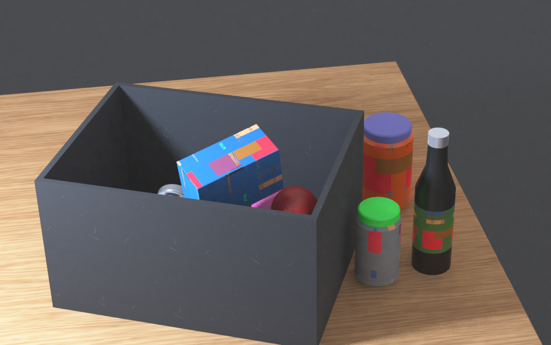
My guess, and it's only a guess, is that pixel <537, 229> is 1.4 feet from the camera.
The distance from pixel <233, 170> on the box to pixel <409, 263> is 1.2 feet.
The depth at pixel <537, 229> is 10.7 feet.
